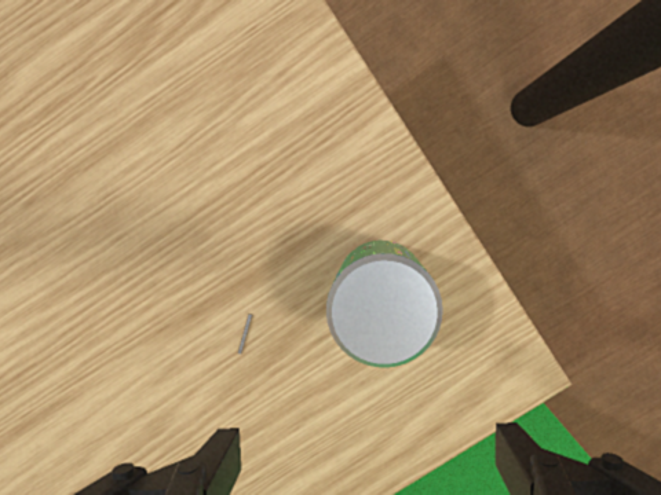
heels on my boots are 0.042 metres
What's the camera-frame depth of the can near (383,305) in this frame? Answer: 0.282 metres.
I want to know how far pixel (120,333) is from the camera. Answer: 0.417 metres.
